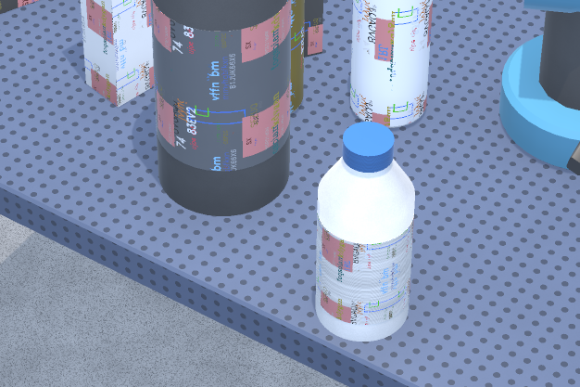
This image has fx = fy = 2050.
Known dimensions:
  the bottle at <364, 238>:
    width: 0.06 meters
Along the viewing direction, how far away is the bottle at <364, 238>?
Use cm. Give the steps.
True size ≈ 6.0 cm, as given
Edges: (317, 229), (412, 233)
Apparent size = √((412 − 317)² + (233 − 229)²) = 95 px
Depth = focal length × true size / apparent size = 2050 × 6.0 / 95 = 129.5 cm
